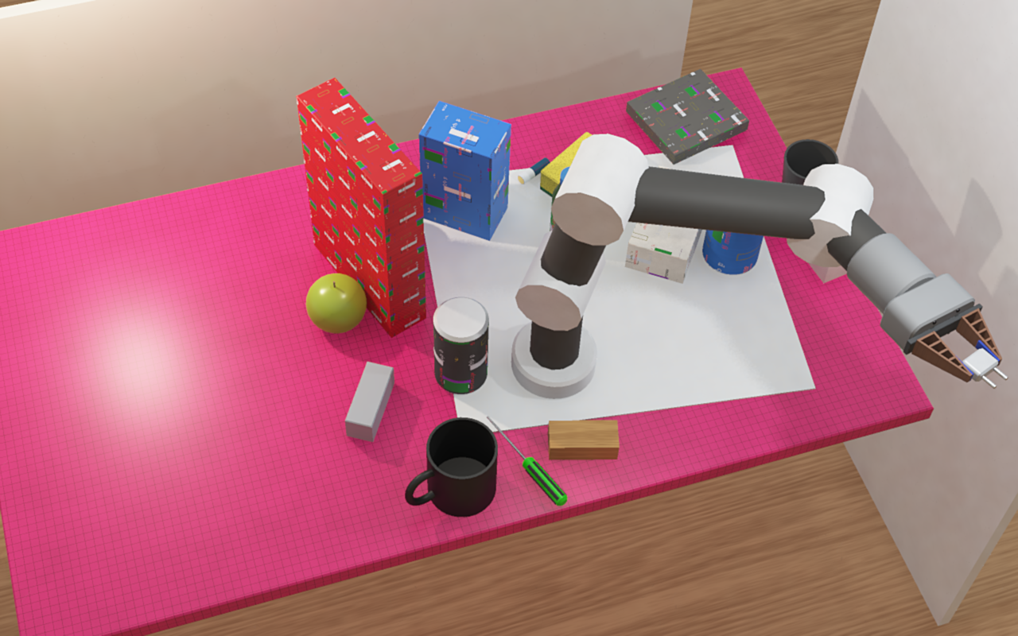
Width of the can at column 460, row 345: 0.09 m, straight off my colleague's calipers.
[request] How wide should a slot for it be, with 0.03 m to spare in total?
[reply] 0.12 m
